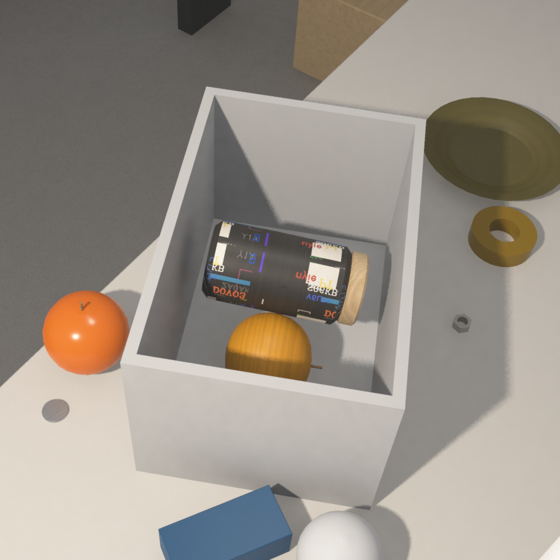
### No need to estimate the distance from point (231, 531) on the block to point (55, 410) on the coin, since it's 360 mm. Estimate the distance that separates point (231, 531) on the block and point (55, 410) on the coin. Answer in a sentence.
A string stretched from point (231, 531) on the block to point (55, 410) on the coin would measure 360 mm.

